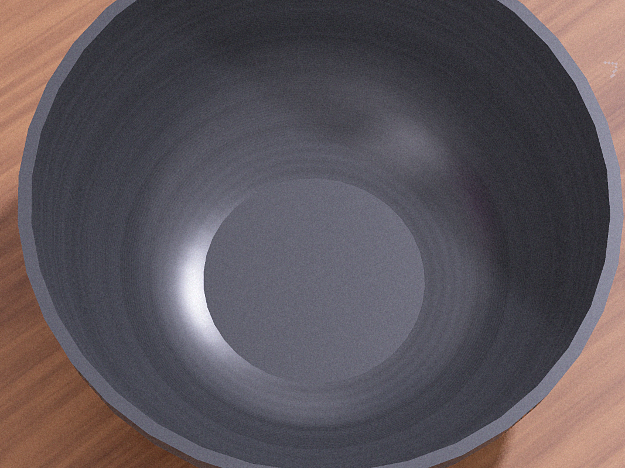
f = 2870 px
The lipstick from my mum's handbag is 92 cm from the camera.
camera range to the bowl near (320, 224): 69 cm
